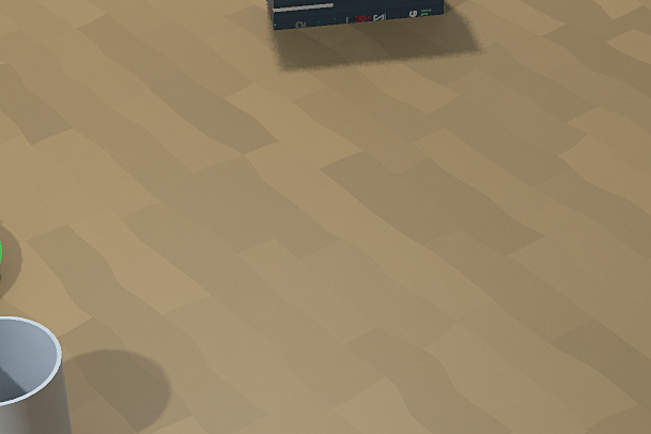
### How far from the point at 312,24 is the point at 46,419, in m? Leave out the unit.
0.632

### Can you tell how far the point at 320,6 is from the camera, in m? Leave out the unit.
1.551

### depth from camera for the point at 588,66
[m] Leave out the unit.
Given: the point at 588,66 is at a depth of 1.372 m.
1.372

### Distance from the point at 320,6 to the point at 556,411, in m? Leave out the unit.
0.516

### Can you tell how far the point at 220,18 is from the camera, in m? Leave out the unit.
1.441

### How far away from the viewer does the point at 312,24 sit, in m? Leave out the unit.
1.426

